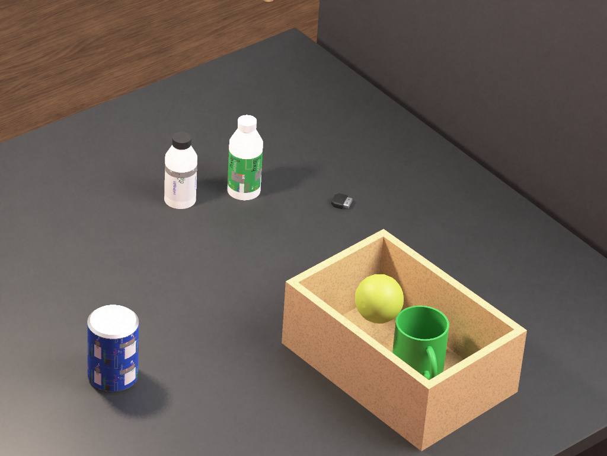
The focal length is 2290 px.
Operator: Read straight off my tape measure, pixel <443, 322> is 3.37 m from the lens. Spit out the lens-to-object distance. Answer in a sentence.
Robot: The answer is 3.37 m.
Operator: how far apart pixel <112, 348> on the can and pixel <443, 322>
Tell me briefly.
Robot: 0.49 m
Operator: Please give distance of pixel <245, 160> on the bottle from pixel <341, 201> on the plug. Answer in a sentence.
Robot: I get 0.17 m.
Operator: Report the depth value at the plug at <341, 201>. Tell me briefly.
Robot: 3.7 m from the camera.
